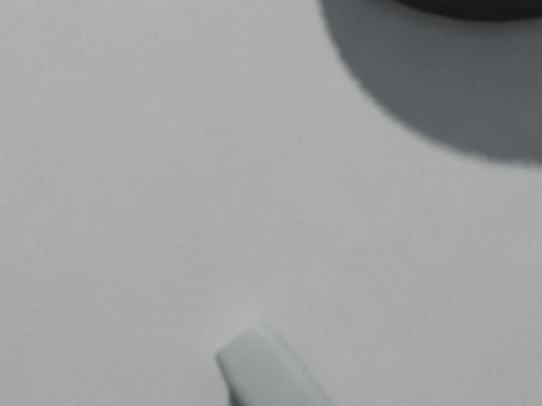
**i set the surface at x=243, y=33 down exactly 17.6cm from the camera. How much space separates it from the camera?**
The depth is 17.6cm.

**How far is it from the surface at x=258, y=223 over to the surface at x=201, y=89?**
2.6cm

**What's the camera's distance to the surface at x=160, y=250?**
That's 16.8cm.

